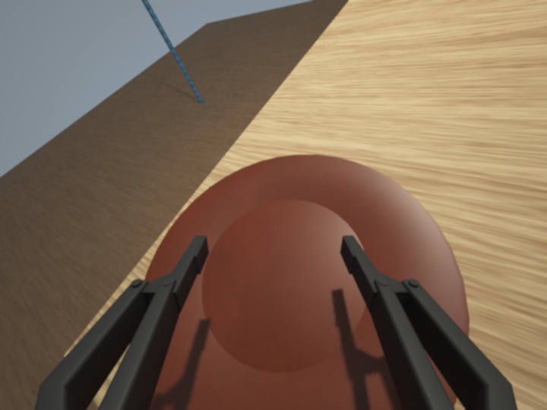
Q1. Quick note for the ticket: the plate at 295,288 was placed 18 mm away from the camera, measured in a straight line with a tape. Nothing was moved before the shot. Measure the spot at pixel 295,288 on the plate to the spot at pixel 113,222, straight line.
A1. Looks like 199.6 centimeters.

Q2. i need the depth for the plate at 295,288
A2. I think there's been a mix-up: it looks like 18.2 centimeters, not 18 mm.

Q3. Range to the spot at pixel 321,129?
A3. It's about 29.7 centimeters away.

